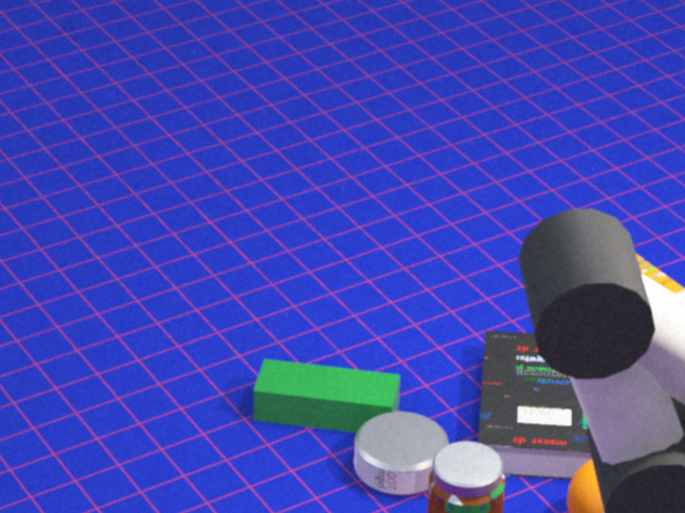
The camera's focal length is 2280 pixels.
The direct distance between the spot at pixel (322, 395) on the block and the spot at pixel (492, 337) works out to 19 cm.
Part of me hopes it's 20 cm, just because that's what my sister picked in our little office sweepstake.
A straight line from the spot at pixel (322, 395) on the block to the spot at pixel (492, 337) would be 19 cm long.
